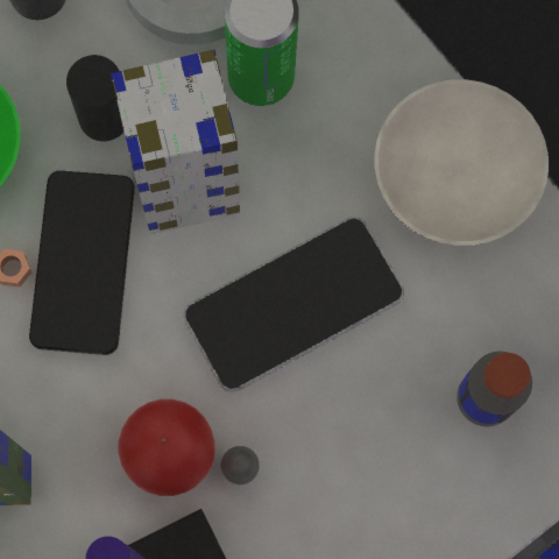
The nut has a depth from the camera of 47.9 in.
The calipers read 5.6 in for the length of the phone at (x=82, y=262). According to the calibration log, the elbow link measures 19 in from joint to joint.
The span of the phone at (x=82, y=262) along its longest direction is 5.6 in.
